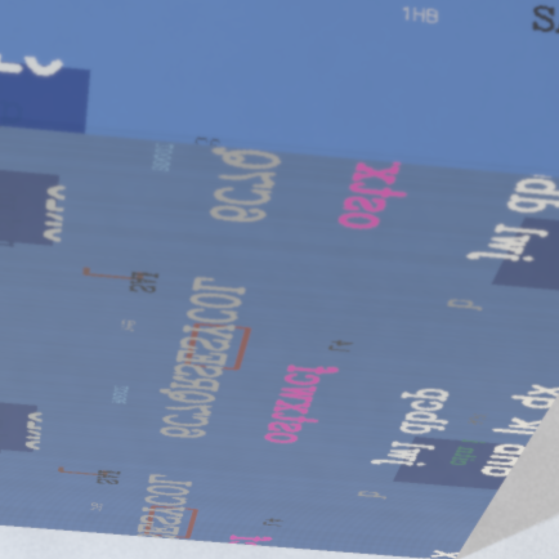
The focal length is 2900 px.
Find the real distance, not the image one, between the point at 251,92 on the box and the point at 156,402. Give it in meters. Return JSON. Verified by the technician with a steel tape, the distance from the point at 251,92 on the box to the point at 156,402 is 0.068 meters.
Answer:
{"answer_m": 0.068}
